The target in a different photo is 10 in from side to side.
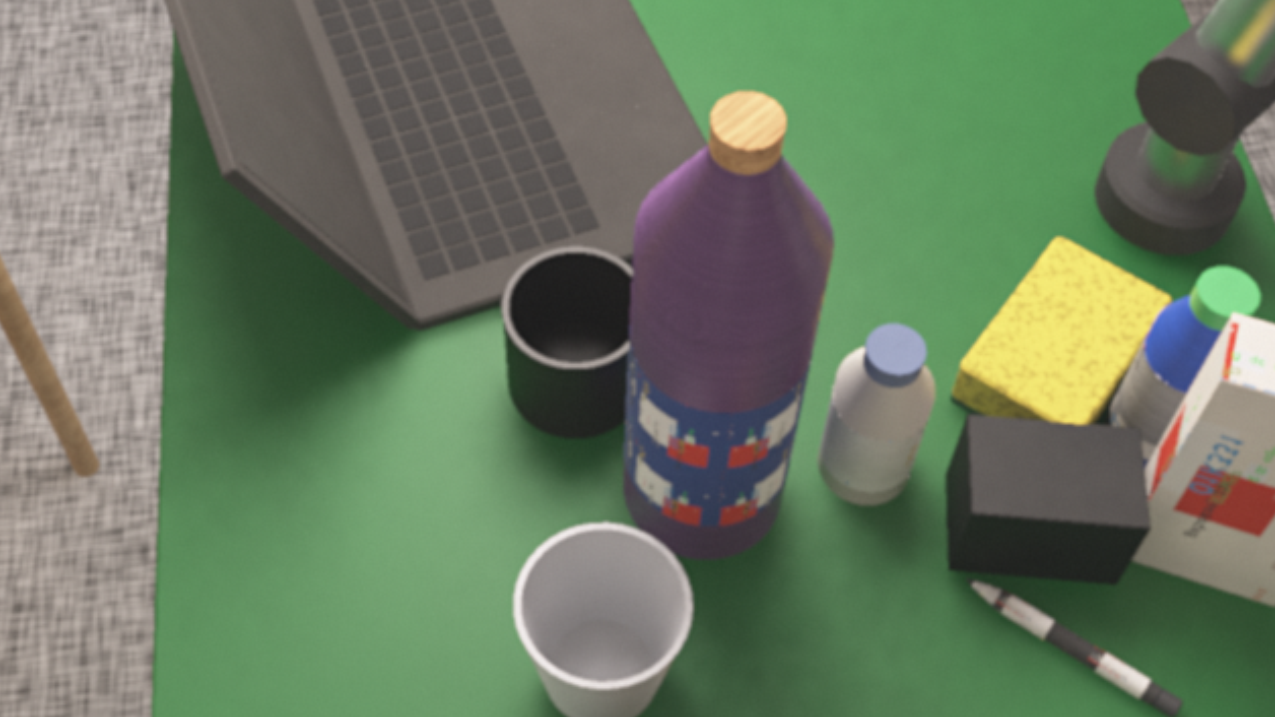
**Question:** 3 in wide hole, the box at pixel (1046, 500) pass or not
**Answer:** No.

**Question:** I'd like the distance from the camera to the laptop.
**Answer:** 42.9 in.

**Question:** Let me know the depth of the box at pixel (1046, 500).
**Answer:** 33.8 in.

